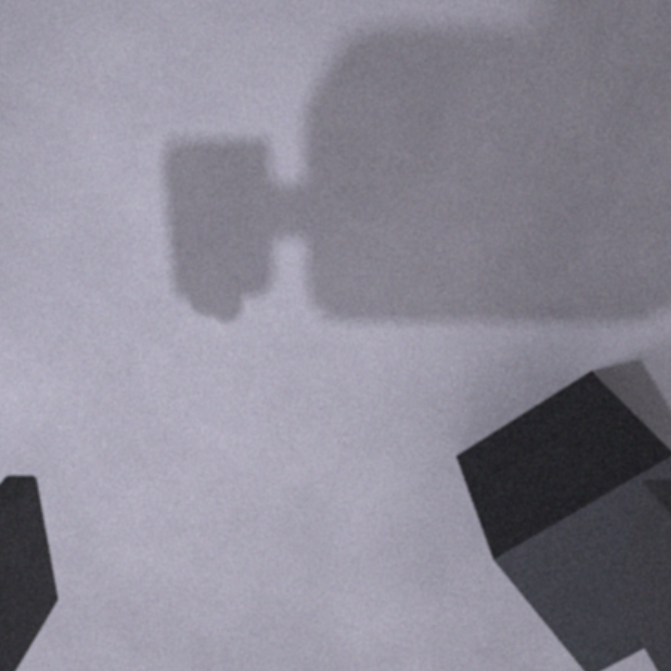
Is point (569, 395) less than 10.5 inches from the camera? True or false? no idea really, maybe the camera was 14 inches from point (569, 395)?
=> true
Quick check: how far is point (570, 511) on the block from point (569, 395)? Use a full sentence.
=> A straight line from point (570, 511) on the block to point (569, 395) would be 2.2 inches long.
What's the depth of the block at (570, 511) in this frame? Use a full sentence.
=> The distance from the camera to the block at (570, 511) is 7.1 inches.
